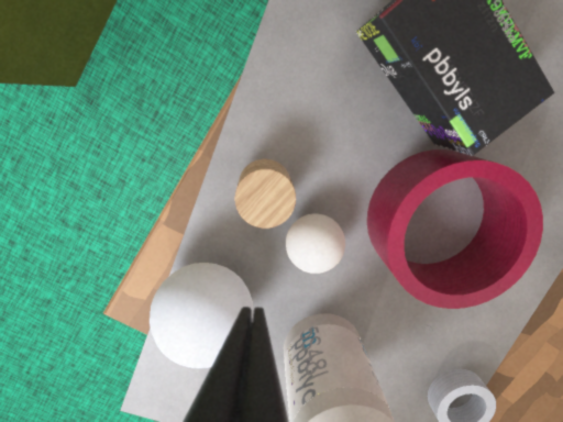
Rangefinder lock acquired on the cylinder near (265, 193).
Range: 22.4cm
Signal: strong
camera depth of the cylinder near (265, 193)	22.4cm
